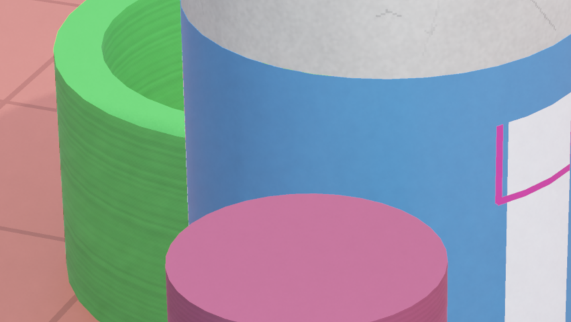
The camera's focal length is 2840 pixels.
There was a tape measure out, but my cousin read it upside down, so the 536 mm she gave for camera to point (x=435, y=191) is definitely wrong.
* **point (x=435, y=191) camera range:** 394 mm
